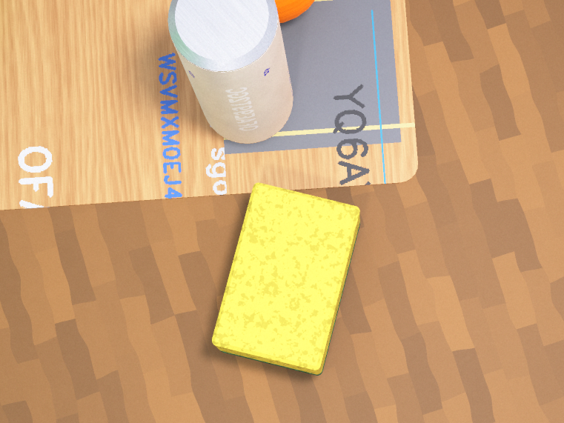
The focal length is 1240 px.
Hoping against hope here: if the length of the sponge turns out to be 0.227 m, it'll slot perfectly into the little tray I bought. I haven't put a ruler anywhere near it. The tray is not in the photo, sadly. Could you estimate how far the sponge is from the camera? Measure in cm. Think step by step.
True size: about 9.5 cm
Edges: (265, 362), (308, 195)
Apparent size = sqrt((308 - 265)^2 + (362 - 195)^2) = 172 px
Depth = focal length * true size / apparent size = 1240 * 9.5 / 172 = 68.5 cm
